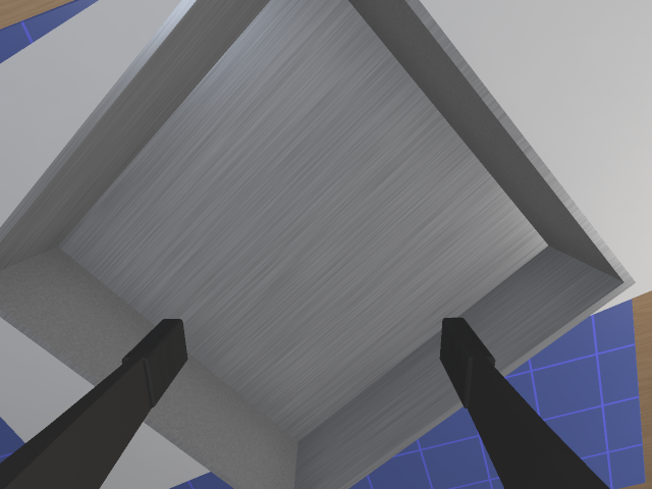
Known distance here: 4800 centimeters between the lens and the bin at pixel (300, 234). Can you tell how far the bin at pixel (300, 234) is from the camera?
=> 4800 centimeters can't be right. It looks like about 26.6 centimeters.
